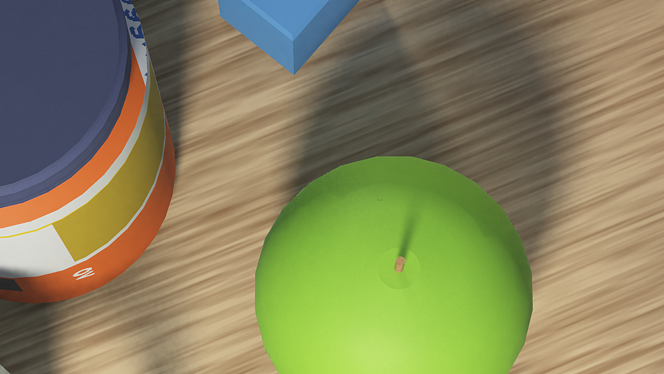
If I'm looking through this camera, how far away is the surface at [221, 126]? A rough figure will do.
61 centimeters
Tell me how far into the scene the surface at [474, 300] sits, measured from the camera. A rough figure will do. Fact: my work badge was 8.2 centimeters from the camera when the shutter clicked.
52 centimeters
